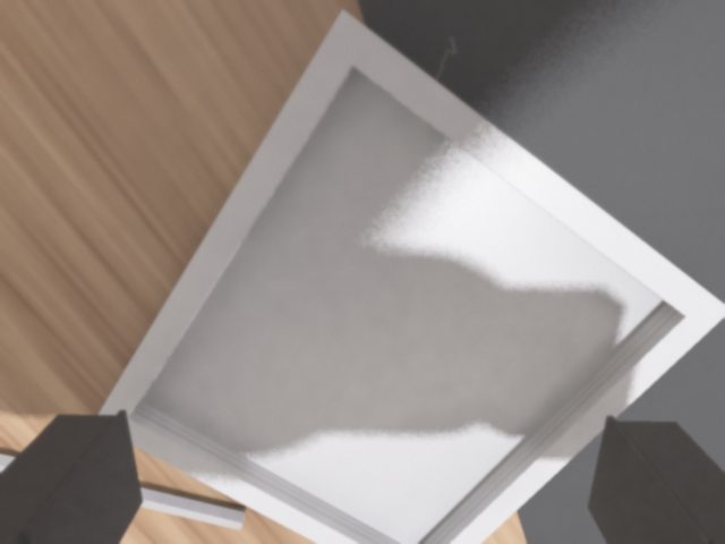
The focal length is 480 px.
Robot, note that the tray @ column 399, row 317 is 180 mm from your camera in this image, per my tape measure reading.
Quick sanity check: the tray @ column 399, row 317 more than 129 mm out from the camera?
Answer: yes
